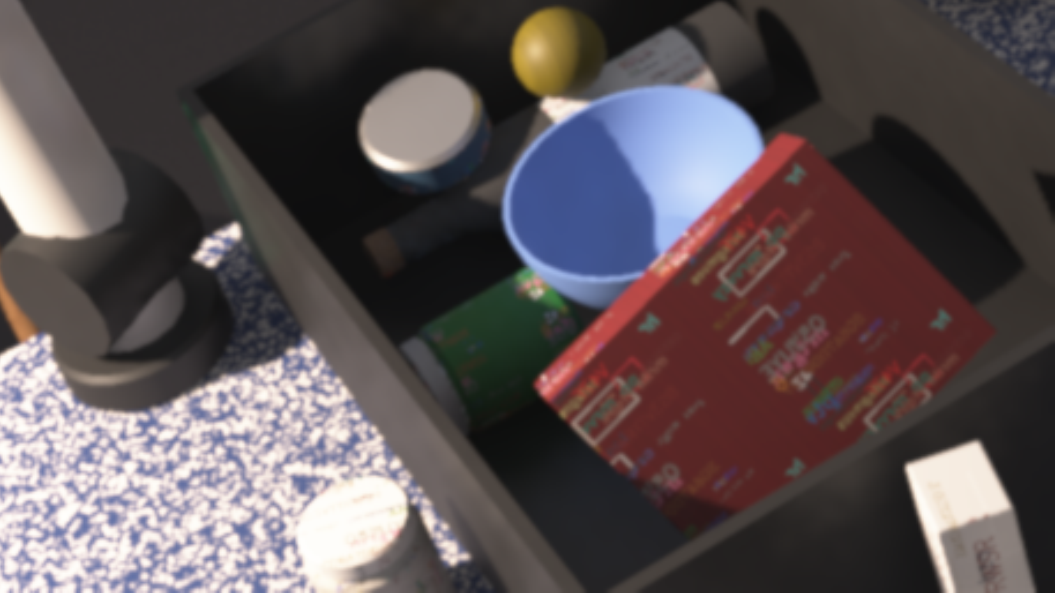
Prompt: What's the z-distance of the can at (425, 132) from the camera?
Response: 1.76m.

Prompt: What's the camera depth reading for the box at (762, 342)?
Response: 1.45m.

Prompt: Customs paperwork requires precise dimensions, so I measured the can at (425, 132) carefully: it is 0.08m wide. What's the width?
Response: 0.08m.

